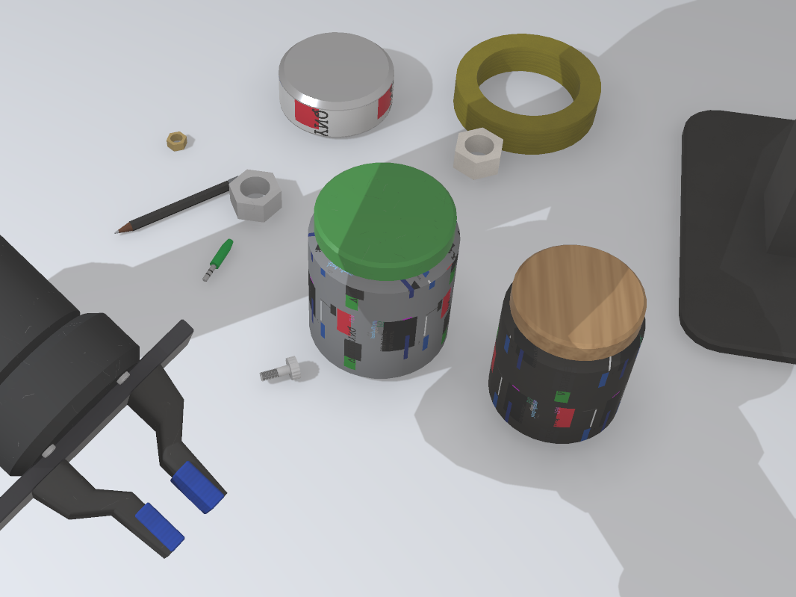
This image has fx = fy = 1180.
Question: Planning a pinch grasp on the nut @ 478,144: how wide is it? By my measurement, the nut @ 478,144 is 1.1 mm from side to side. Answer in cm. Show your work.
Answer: 1.1 mm can't be right, so I'll go by the picture.
Distance: about 83.5 cm
Edge pixels: (456, 150), (500, 157)
Size in the image = sqrt((500 - 456)^2 + (157 - 150)^2) = 45 px
Actual size = distance * size in the image / focal length = 83.5 * 45 / 1180 = 3.2 cm
